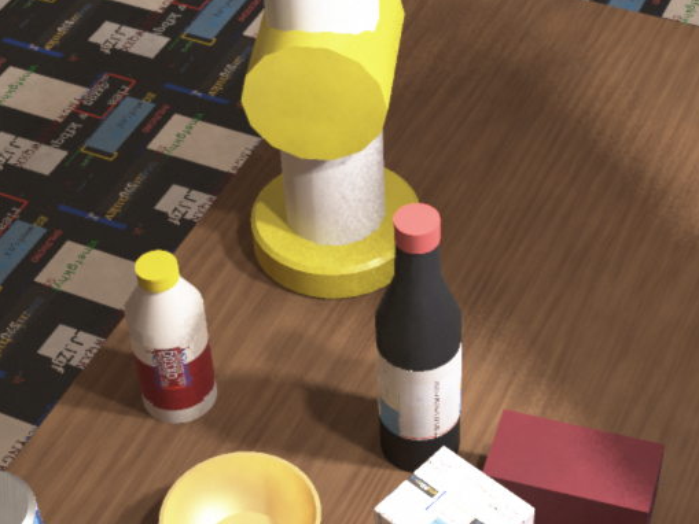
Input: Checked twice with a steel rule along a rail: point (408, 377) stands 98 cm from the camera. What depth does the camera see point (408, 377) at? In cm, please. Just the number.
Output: 98
